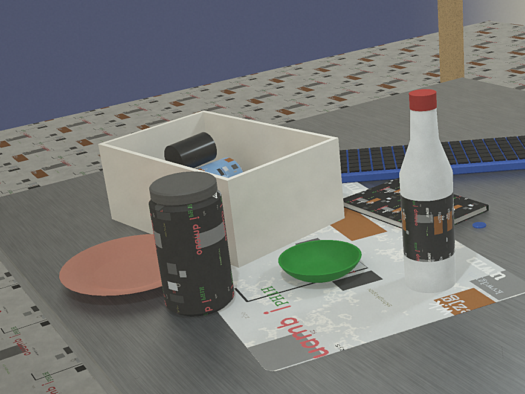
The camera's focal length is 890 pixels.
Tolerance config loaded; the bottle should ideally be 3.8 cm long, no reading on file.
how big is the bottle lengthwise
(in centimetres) 23.5
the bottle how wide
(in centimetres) 5.8
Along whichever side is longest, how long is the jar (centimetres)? 16.7
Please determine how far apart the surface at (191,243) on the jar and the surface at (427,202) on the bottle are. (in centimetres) 26.7
